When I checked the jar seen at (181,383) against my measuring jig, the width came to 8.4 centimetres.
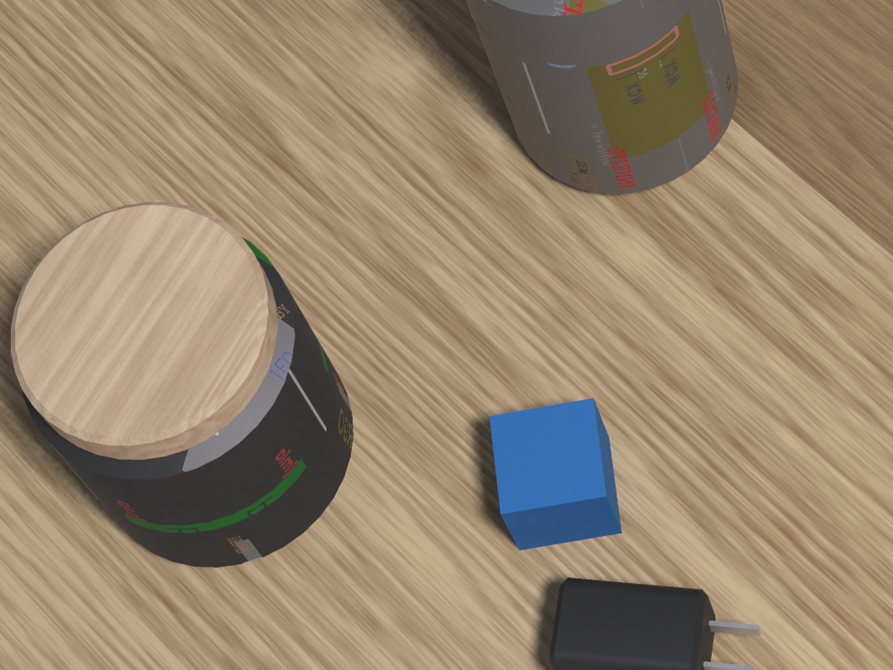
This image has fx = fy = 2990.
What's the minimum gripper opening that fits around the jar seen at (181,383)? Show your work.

Actual size ≈ 8.4 cm (from the question)
Answer: 8.4 cm
